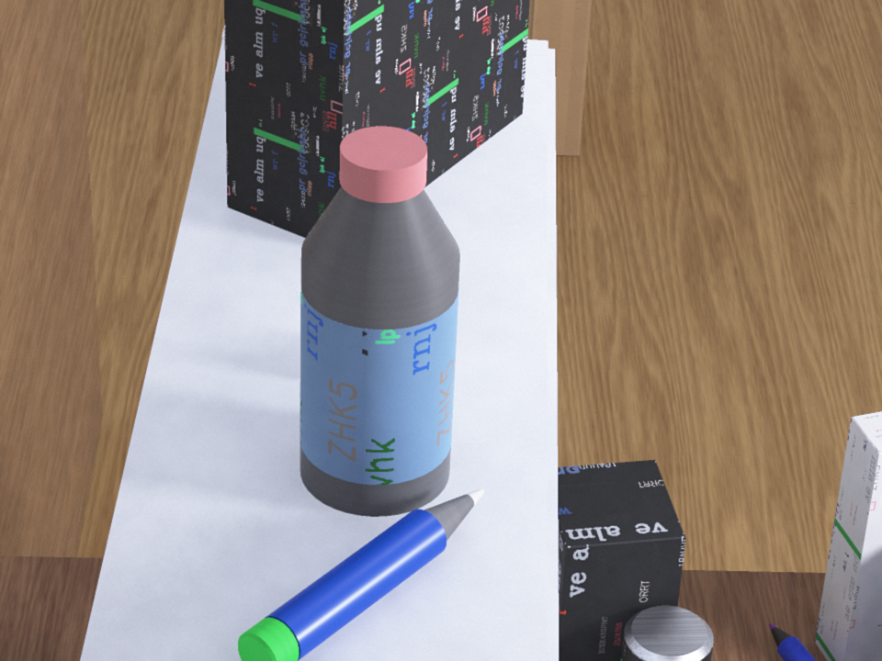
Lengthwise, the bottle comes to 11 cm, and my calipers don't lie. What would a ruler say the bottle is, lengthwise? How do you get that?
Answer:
Physical size = 11.0 cm (given)
Answer: 11.0 cm
